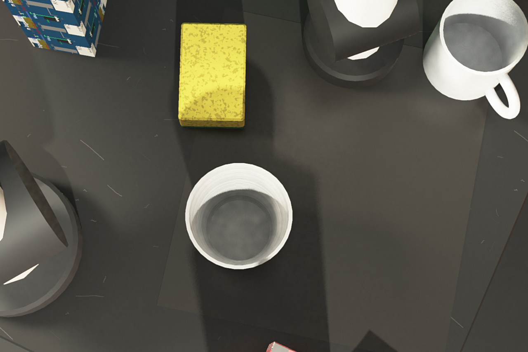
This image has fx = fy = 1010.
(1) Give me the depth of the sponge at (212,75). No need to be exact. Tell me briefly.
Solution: The depth of the sponge at (212,75) is 94 cm.
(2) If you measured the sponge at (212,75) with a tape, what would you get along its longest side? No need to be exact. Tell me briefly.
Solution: The true length of the sponge at (212,75), not its pixel size, is 10 cm.
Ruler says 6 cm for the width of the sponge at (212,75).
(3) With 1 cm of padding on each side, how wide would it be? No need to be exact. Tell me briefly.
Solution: That comes to 8 cm.
